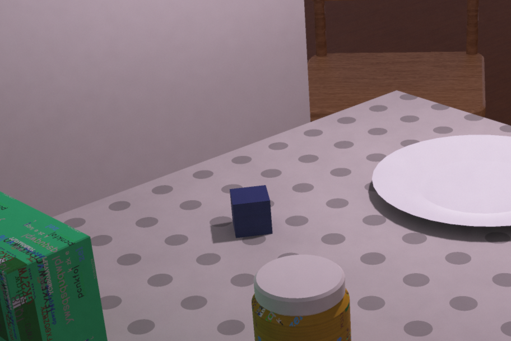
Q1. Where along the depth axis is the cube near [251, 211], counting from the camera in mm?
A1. 1015

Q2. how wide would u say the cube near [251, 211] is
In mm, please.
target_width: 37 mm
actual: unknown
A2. 39

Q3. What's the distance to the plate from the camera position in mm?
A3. 1095

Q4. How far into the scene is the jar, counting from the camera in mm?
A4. 703

